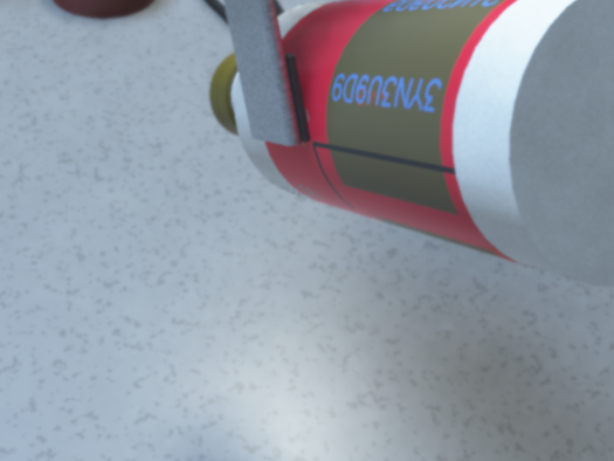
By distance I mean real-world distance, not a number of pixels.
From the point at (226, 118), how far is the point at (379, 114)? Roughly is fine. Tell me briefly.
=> Roughly 4 in in a straight line.
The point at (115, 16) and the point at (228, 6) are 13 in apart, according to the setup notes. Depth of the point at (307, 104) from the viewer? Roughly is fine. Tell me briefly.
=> 9 in from the camera.
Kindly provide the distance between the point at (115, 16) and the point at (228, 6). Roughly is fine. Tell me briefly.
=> Straight line: 13 in.
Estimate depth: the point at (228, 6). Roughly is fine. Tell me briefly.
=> It's 9 in away.
